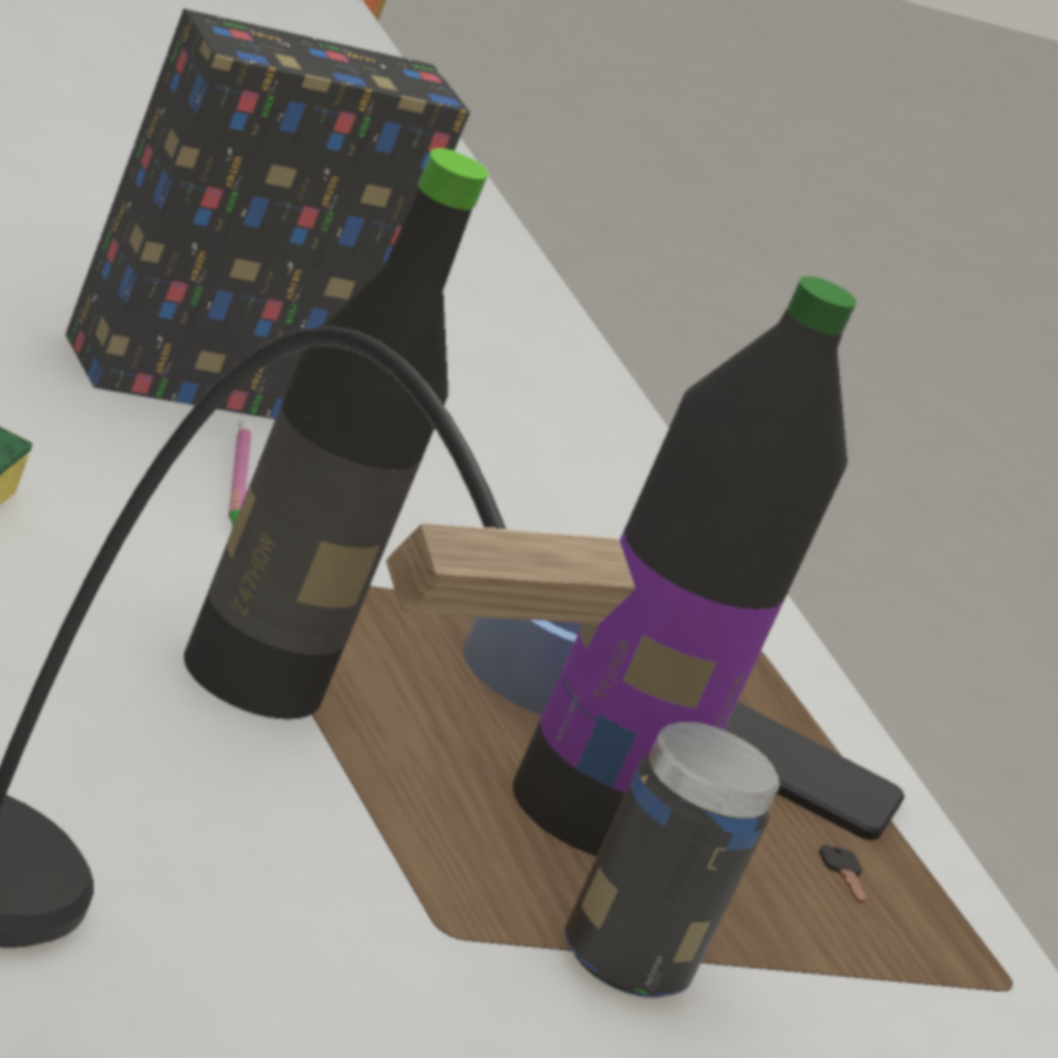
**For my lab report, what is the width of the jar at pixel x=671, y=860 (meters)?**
Approx. 0.06 metres.

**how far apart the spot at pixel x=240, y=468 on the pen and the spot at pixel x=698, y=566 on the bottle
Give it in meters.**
Approx. 0.39 metres.

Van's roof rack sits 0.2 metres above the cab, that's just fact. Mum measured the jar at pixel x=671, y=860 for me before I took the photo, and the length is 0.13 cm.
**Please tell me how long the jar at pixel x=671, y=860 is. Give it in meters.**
I think there's been a mix-up: it looks like 0.13 metres, not 0.13 cm.

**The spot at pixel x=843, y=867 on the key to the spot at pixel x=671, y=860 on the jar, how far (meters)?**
Approx. 0.25 metres.

